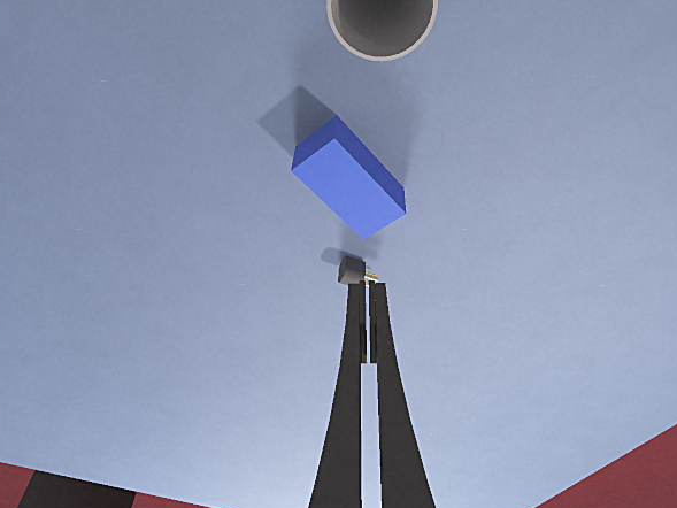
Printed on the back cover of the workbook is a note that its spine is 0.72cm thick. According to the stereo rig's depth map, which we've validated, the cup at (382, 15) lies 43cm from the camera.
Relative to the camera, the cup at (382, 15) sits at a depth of 43cm.
